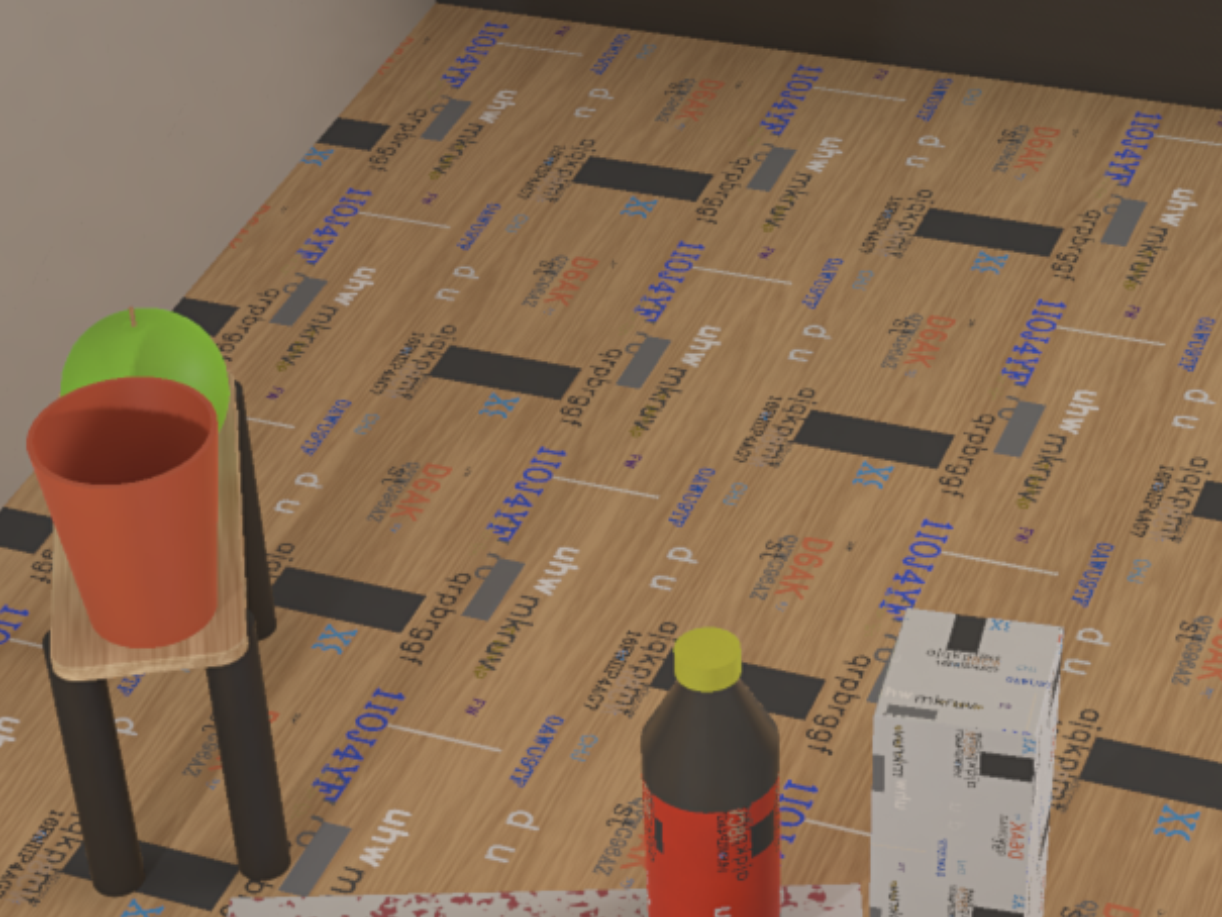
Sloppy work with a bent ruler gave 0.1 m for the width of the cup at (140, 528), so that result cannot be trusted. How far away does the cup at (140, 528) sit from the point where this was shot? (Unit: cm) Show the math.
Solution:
Real size ~ 7.5 cm
Edge pixels: (51, 512), (217, 512)
Size in pixels = 217 - 51 = 166 px
Focal length ~ 3120 px
Distance = focal length * real size / size in pixels = 3120 * 7.5 / 166 = 141.0 cm
